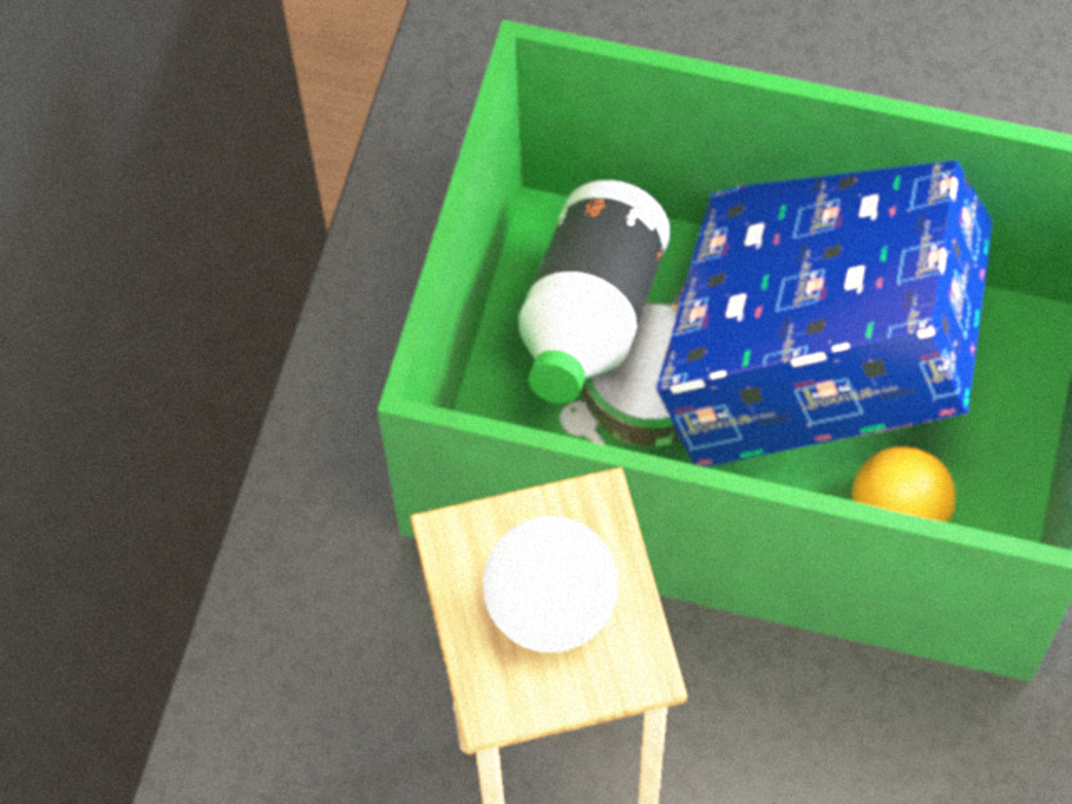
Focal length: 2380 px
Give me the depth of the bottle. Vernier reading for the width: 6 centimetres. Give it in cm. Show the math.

True size = 6.0 cm, as given
Opposite edges: (538, 273), (640, 314)
Apparent size = √((640 - 538)² + (314 - 273)²) = 110 px
Depth = focal length · true size / apparent size = 2380 · 6.0 / 110 = 129.8 cm
